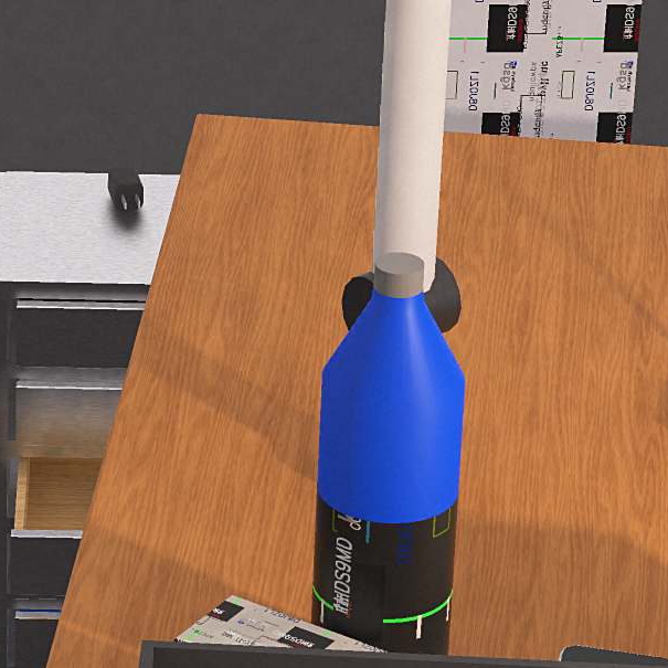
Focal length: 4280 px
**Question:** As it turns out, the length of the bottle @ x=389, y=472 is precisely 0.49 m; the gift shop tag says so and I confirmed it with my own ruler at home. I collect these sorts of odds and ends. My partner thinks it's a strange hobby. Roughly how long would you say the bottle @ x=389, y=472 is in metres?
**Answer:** 0.49 m.

